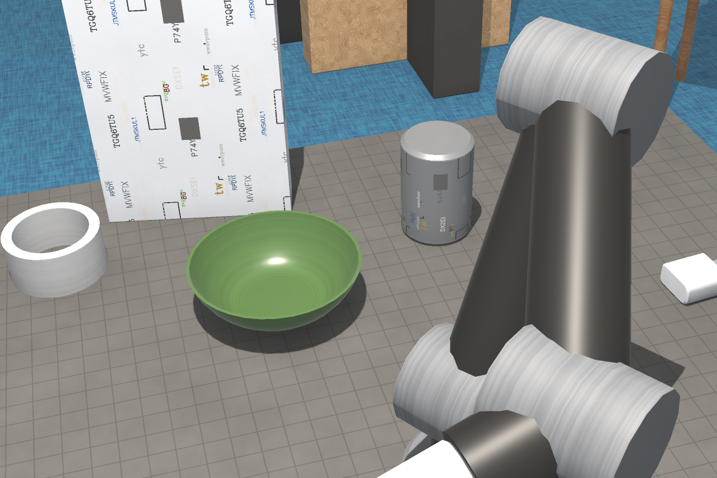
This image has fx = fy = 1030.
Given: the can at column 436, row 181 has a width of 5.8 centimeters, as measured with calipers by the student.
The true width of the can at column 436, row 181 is 5.8 centimeters.
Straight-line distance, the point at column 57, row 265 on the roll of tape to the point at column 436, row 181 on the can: 30.4 centimeters.
